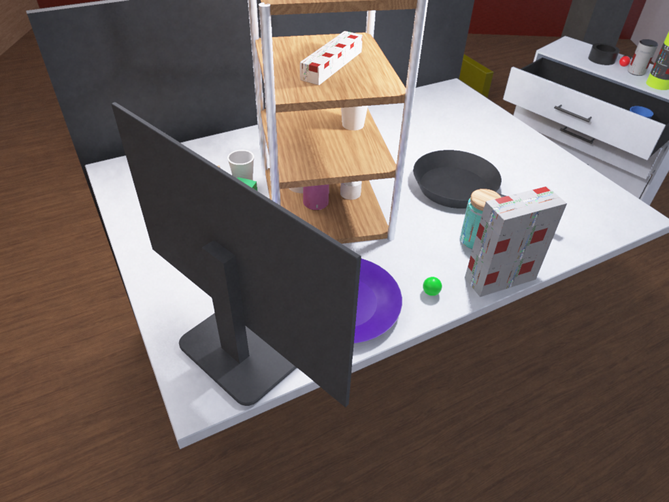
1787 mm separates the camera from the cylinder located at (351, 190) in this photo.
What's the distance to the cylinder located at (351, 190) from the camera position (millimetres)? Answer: 1787 mm
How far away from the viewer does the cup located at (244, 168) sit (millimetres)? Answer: 1801 mm
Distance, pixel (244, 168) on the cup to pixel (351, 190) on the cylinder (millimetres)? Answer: 369 mm
